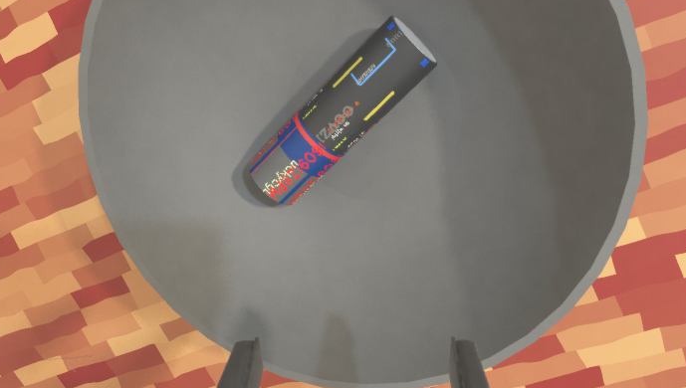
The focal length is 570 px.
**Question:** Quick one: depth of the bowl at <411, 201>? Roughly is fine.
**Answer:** 21 cm

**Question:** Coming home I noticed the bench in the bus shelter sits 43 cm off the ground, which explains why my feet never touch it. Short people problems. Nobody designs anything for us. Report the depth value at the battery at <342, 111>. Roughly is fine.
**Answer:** 18 cm

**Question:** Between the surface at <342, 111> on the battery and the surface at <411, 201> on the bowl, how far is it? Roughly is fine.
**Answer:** 5 cm

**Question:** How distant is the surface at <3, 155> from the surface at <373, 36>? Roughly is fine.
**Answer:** 17 cm

